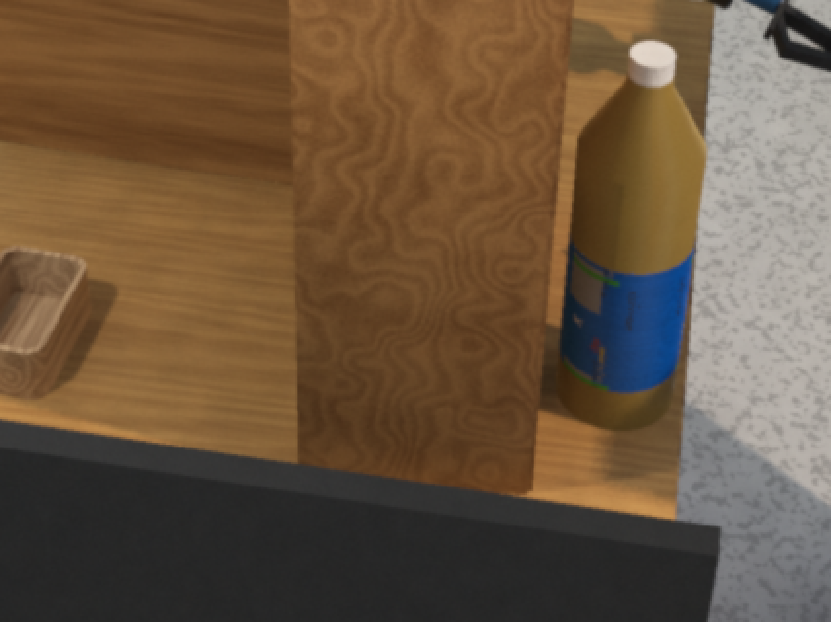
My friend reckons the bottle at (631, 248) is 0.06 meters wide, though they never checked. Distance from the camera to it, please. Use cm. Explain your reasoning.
Real size: about 8.4 cm
Endpoints: (570, 228), (692, 243)
Size in pixels = sqrt((692 - 570)^2 + (243 - 228)^2) = 123 px
Focal length: about 2010 px
Depth = focal length * real size / size in pixels = 2010 * 8.4 / 123 = 137.3 cm
